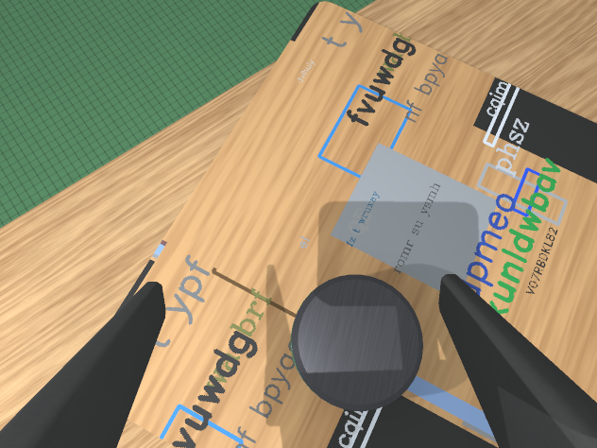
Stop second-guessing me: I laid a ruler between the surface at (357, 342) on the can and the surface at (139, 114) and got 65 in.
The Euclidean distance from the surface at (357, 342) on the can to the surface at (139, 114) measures 65 in.
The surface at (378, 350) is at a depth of 14 in.
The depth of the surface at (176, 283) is 16 in.
